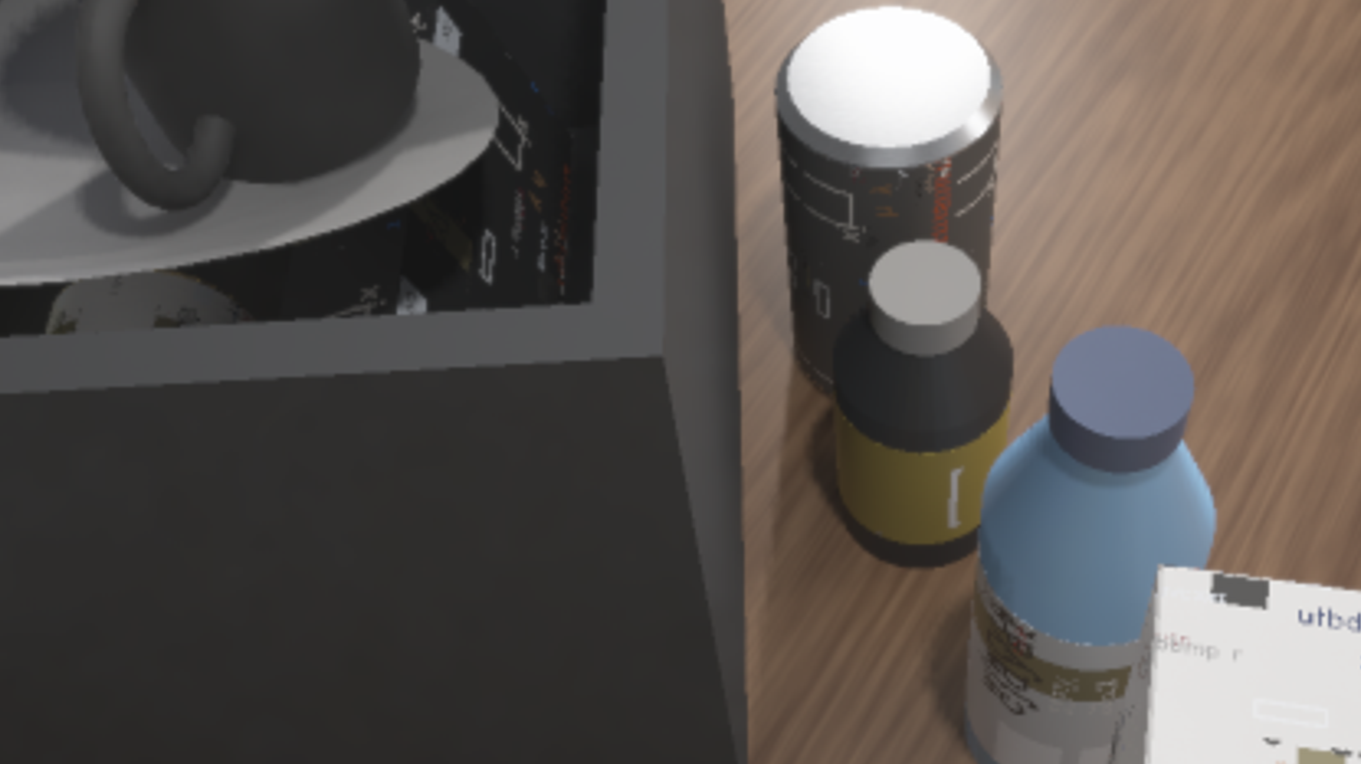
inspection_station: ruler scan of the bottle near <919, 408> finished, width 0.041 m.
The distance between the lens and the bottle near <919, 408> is 0.375 m.
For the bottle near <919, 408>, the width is 0.041 m.
